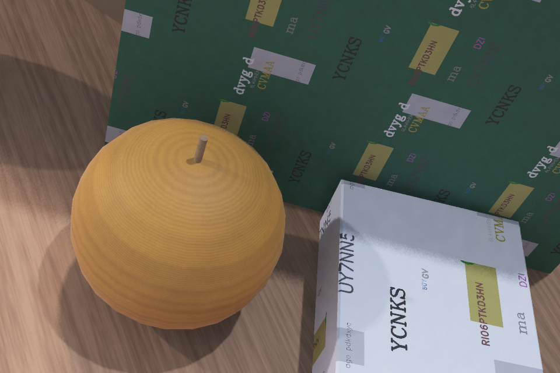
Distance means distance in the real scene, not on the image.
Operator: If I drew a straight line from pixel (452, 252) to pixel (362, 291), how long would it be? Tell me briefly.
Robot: The distance is about 4.4 cm.
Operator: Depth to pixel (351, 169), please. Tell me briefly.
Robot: It's about 30.5 cm away.
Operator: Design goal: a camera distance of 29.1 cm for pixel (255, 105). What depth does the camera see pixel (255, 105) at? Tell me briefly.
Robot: The camera is 28.6 cm from pixel (255, 105).
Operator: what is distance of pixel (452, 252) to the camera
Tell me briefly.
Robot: It's about 29.3 cm away.
